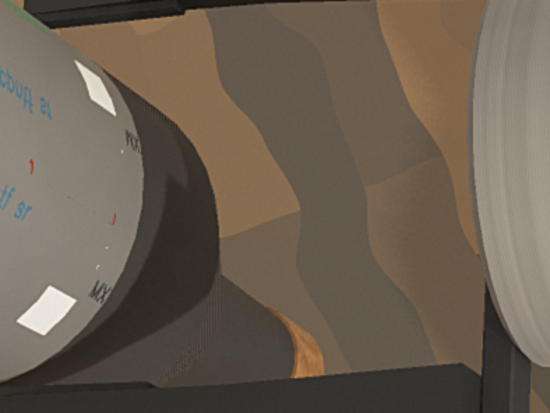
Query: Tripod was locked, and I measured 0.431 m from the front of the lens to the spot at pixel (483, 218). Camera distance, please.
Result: 0.431 m.
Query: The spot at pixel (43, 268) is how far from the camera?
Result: 0.469 m.
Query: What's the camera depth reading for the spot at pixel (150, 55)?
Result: 0.811 m.
